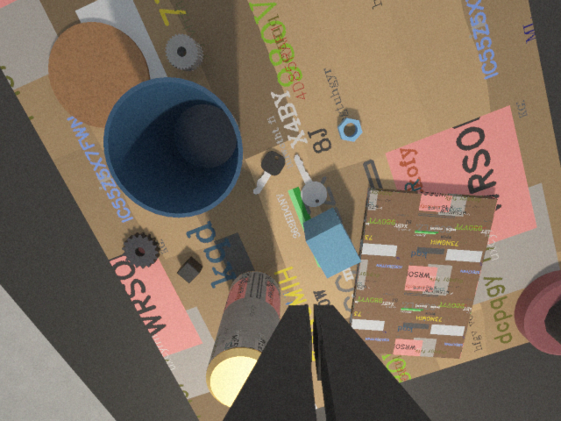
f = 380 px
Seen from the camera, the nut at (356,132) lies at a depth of 34.3 centimeters.
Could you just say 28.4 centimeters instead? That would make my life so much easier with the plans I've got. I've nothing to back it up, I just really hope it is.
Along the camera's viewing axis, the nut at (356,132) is 34.3 centimeters out.
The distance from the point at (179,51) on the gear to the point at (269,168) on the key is 12.7 centimeters.
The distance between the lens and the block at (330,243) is 32.6 centimeters.
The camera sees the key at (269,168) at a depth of 35.7 centimeters.
